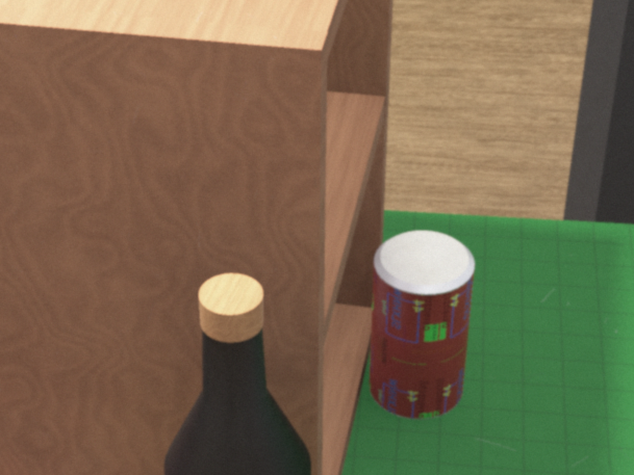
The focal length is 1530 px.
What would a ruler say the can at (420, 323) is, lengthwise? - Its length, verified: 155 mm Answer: 155 mm
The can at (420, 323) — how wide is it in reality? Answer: approx. 75 mm
